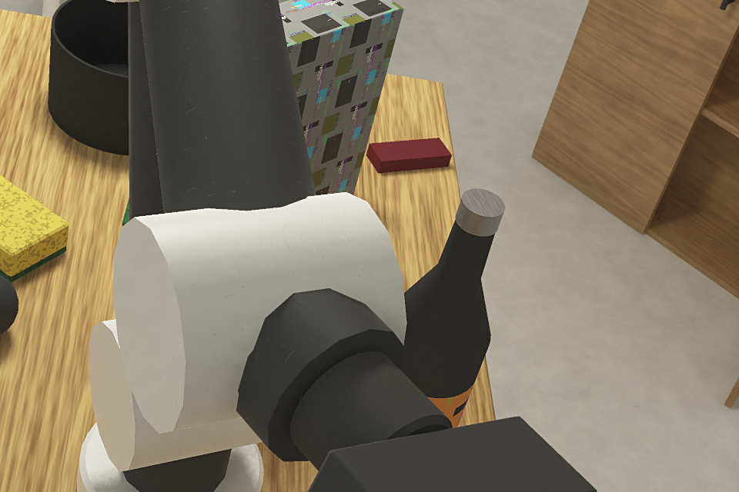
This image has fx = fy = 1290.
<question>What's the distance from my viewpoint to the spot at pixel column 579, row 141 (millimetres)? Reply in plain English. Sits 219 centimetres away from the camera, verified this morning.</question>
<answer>Depth: 2190 millimeters.</answer>
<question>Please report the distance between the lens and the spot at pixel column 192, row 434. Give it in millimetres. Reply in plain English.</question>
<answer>The camera is 729 millimeters from the spot at pixel column 192, row 434.</answer>
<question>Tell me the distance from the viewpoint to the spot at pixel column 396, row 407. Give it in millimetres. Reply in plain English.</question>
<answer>It's 474 millimeters away.</answer>
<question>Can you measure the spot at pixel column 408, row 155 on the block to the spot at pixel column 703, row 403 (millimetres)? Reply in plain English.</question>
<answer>I get 914 millimeters.</answer>
